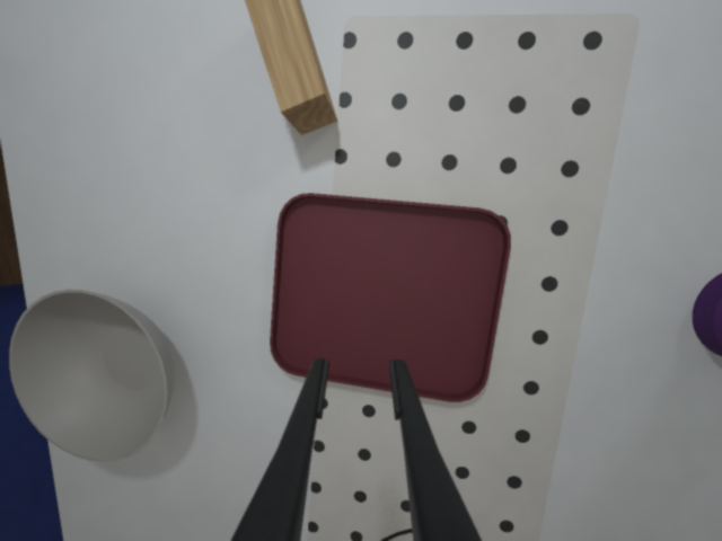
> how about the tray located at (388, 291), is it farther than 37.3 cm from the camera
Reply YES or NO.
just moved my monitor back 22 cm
NO
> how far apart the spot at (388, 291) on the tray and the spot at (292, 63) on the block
21.6 cm
